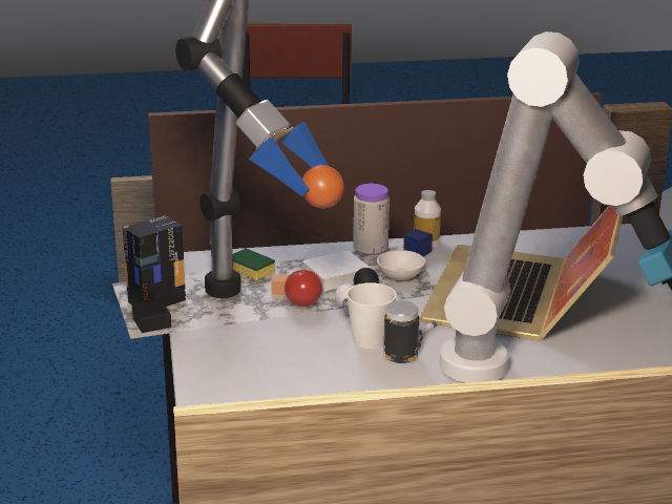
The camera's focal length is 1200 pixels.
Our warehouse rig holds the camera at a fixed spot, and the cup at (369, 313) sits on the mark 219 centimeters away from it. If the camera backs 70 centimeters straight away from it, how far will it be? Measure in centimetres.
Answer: 289 centimeters
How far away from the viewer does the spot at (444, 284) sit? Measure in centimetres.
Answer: 245 centimeters
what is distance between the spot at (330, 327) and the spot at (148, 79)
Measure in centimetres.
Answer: 473 centimeters
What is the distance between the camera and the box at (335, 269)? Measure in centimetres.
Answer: 247 centimeters
